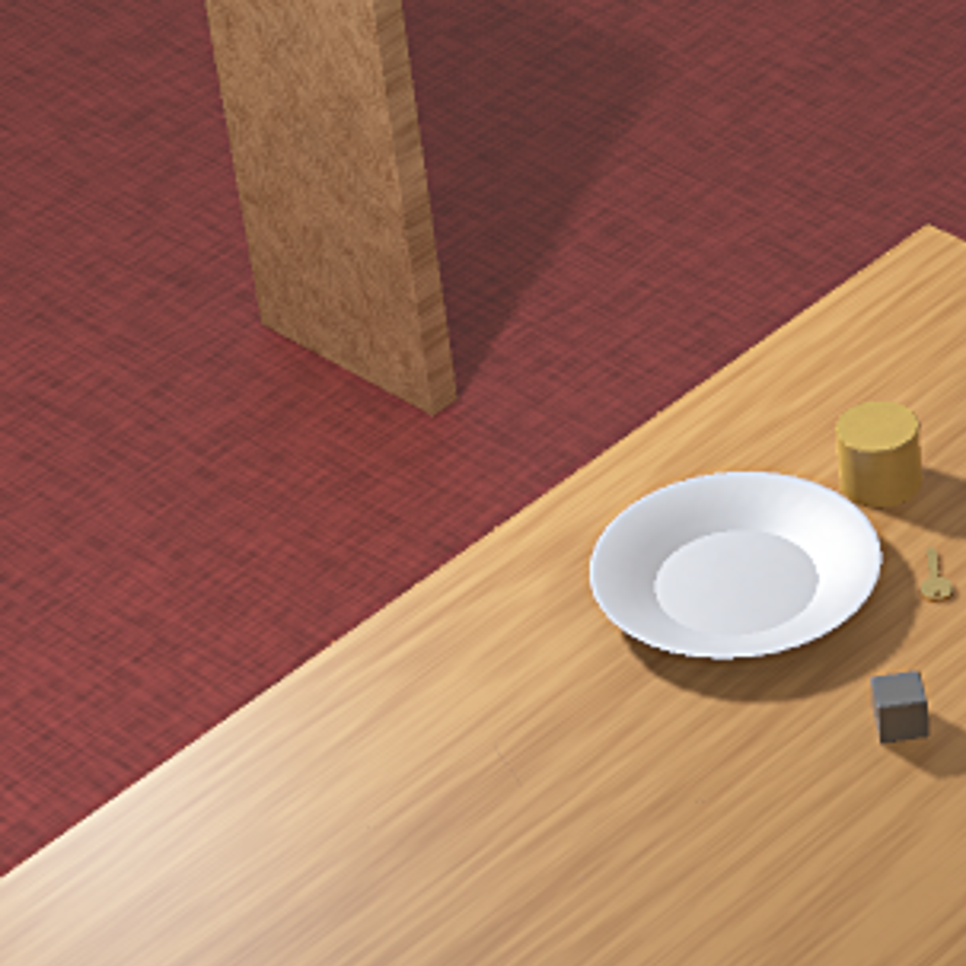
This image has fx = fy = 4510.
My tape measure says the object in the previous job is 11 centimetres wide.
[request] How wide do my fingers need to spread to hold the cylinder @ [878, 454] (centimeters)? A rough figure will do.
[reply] approx. 5 centimetres
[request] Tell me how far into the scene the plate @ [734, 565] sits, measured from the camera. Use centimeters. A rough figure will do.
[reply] approx. 270 centimetres
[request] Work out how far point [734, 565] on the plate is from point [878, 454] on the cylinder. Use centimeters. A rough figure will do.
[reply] approx. 11 centimetres
